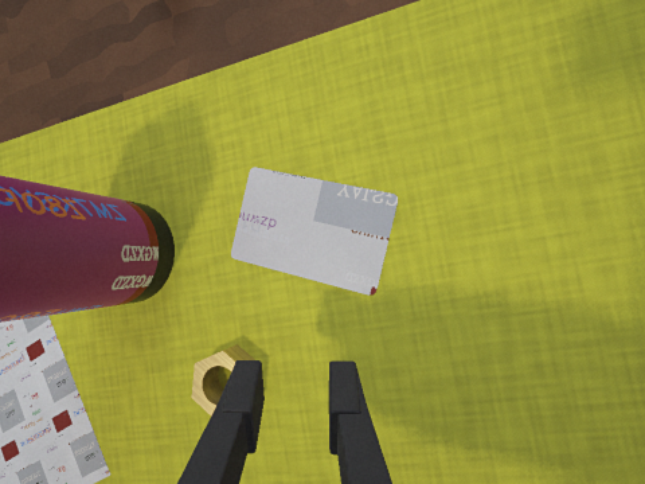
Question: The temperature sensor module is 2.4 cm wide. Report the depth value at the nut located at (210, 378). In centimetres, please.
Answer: 21.9 cm

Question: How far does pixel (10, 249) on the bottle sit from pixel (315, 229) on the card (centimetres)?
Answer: 13.3 cm

